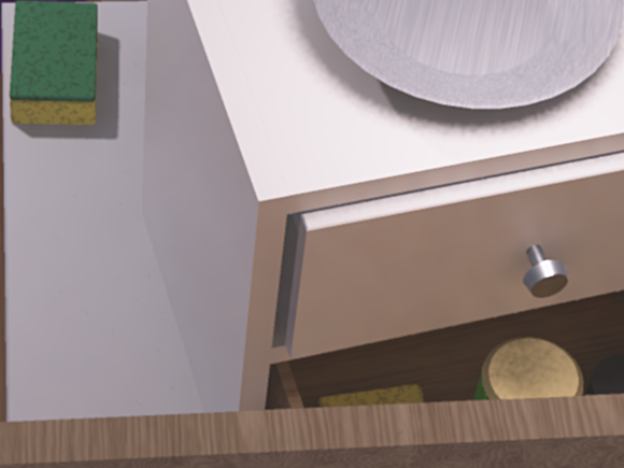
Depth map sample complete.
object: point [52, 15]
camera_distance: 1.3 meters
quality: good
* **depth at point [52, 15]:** 1.3 meters
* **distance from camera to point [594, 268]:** 1.05 meters
